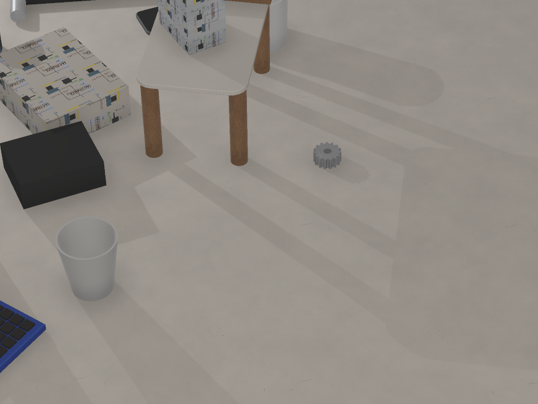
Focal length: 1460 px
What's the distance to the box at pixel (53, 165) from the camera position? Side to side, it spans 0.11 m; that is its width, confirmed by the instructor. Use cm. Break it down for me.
Actual size ≈ 11.0 cm, as given
Opposite edges: (8, 177), (98, 151)
Size in pixels = √((98 − 8)² + (177 − 151)²) = 94 px
Distance = focal length × actual size ÷ size in pixels = 1460 × 11.0 ÷ 94 = 170.9 cm
